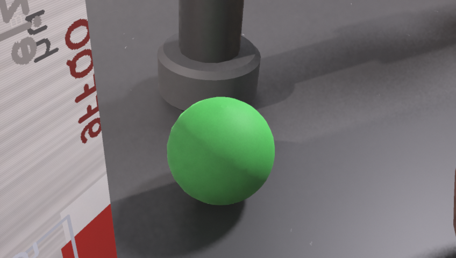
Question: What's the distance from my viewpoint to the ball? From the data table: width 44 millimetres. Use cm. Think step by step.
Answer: Physical size ~ 4.4 cm (given)
Endpoints: (182, 113), (258, 189)
Apparent size = sqrt((258 - 182)**2 + (189 - 113)**2) = 107 px
Focal length ~ 480 px
Depth = focal length * physical size / apparent size = 480 * 4.4 / 107 = 19.7 cm
